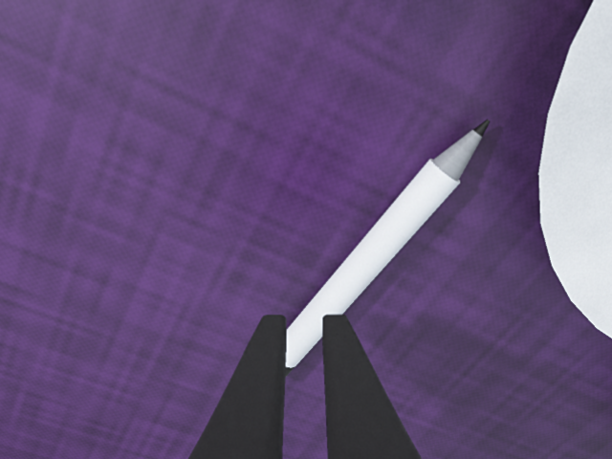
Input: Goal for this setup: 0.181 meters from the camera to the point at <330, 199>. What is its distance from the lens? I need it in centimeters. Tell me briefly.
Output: Around 16 centimeters.
